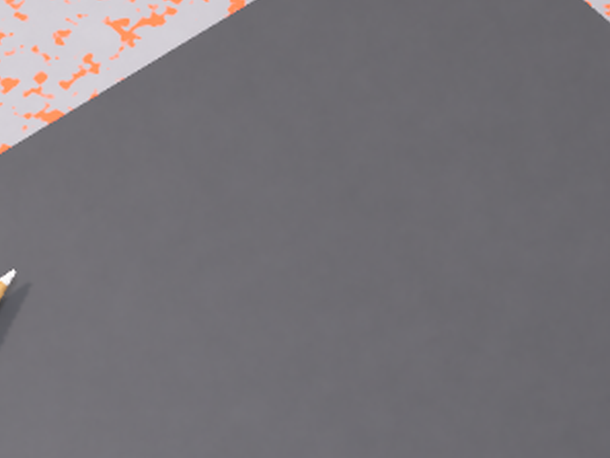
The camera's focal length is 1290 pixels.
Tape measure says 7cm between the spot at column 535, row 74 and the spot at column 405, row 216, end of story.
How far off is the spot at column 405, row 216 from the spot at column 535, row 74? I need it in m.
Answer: 0.07 m
